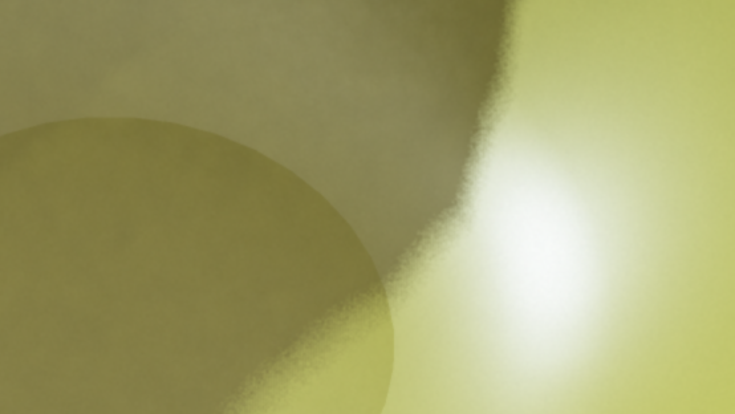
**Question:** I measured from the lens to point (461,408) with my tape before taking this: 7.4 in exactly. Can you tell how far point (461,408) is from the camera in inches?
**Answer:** From what you told me, 7.4 in.

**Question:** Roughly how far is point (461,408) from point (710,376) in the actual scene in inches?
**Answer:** 1 in

